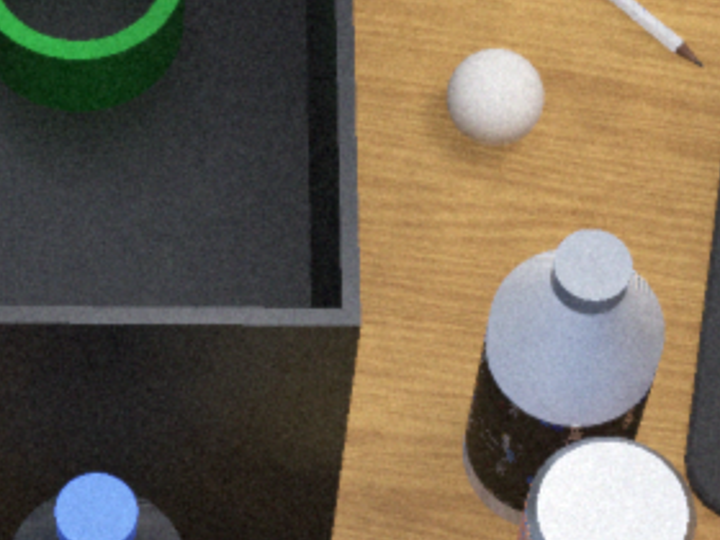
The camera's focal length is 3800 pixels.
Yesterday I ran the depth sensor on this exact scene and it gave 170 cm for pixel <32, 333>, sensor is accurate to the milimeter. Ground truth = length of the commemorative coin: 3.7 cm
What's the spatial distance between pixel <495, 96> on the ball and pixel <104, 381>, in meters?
0.35 meters
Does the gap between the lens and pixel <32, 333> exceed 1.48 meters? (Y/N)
Y
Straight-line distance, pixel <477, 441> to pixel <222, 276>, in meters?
0.18 meters
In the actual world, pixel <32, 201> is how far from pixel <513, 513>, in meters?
0.31 meters
